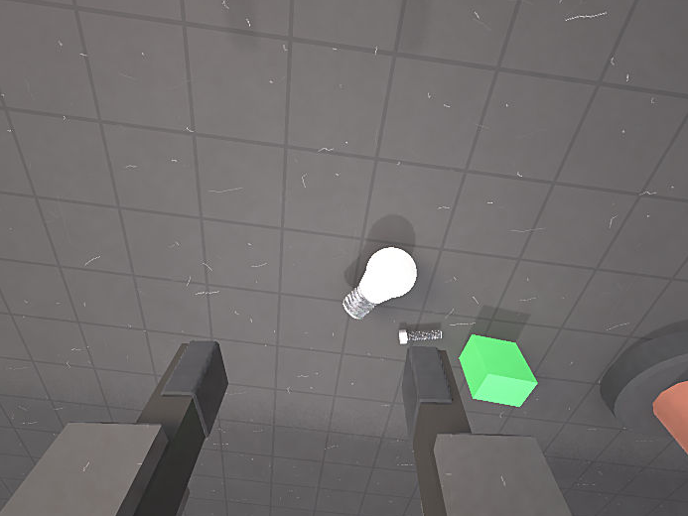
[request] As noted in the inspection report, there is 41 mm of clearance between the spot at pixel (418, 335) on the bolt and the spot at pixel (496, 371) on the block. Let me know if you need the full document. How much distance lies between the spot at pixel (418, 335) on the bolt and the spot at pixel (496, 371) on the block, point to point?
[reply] 41 mm
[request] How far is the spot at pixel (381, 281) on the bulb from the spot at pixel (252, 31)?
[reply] 107 mm
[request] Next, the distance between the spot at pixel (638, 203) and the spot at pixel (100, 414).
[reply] 338 mm
